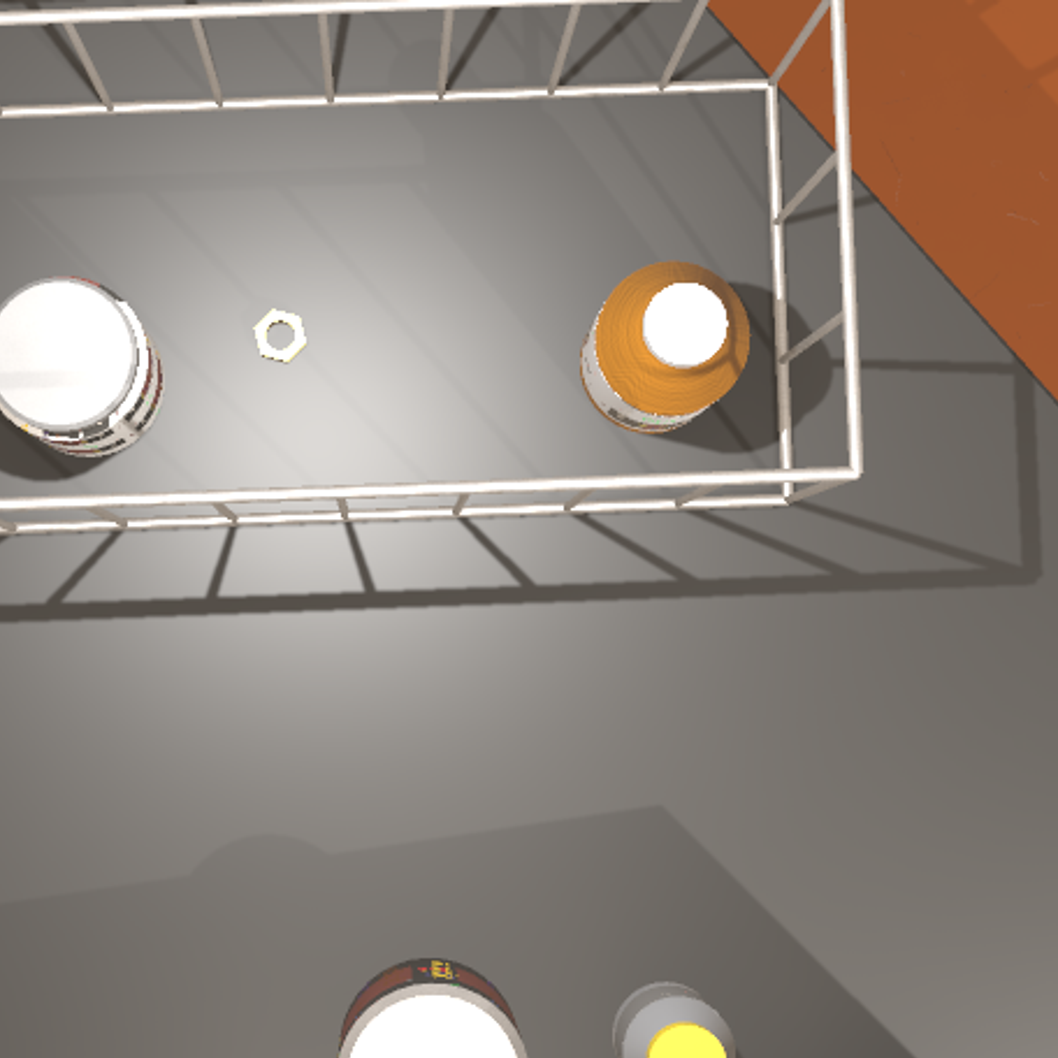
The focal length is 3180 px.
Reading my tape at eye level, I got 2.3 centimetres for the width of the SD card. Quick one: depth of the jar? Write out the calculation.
Physical size ≈ 6.0 cm
Endpoints: (17, 422), (131, 309)
Apparent size = √((131 - 17)² + (422 - 309)²) = 161 px
Depth = focal length · physical size / apparent size = 3180 · 6.0 / 161 = 118.5 cm
